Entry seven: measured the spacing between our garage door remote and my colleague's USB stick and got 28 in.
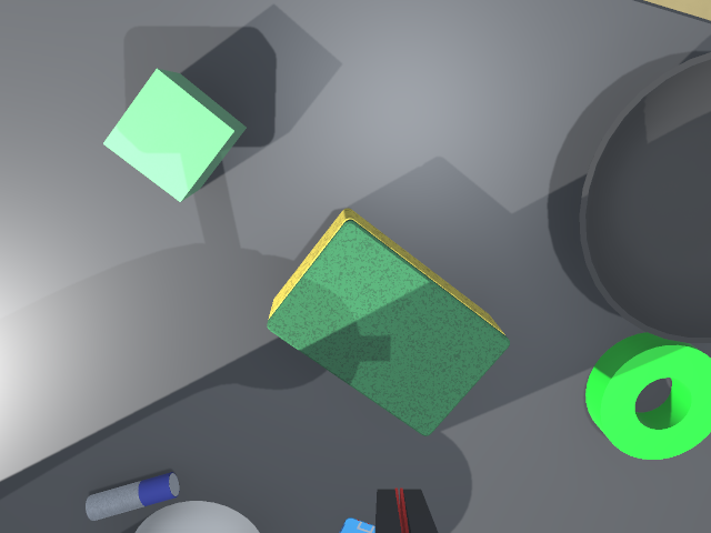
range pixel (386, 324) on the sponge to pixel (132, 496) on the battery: 7 in
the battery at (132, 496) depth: 13 in
